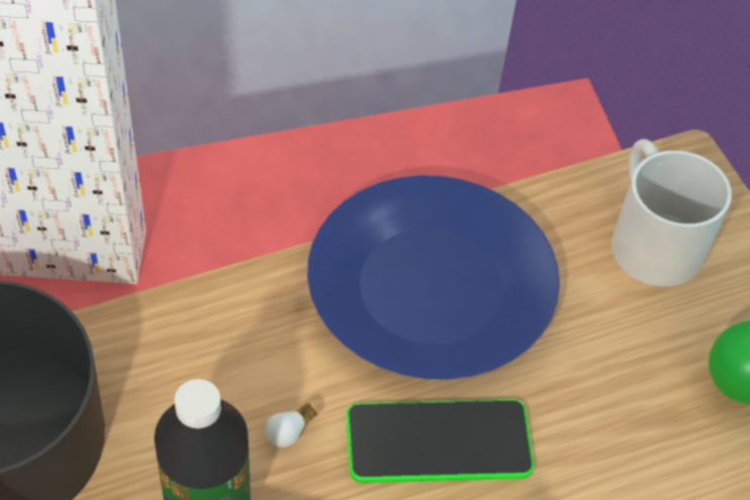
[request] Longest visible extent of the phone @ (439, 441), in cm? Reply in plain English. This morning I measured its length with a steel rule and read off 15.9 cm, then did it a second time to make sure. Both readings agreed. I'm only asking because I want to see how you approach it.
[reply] 15.9 cm.
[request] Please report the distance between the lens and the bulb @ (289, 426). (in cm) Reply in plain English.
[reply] It's 118.7 cm away.
